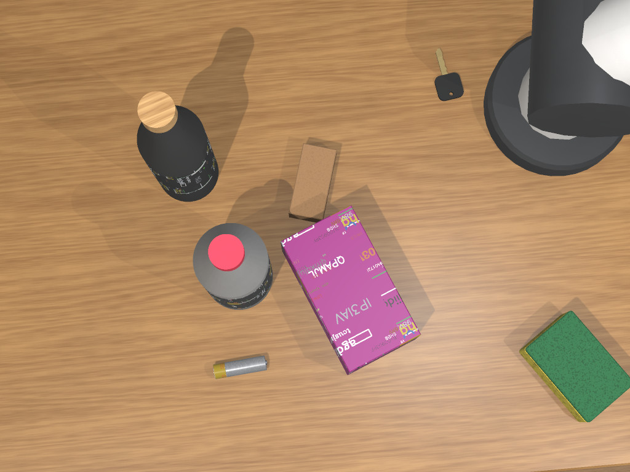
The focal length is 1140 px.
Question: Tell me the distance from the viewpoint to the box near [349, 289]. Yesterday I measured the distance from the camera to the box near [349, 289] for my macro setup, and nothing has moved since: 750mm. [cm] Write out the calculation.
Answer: Depth = 75.0 cm (given)
There's nothing to calculate: the depth is 75.0 cm.
